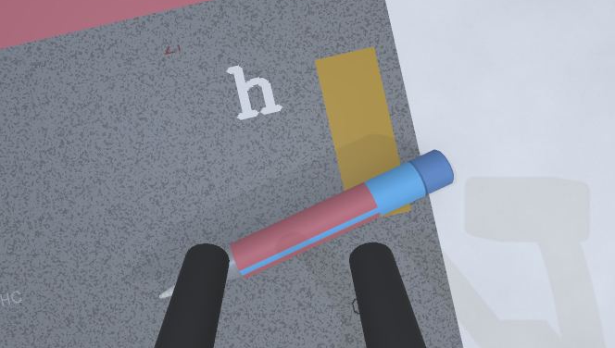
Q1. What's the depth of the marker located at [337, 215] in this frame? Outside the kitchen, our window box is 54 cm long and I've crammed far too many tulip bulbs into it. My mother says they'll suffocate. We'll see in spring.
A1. Approximately 17.7 cm.

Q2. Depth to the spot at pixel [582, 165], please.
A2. I'd say 19.8 cm.

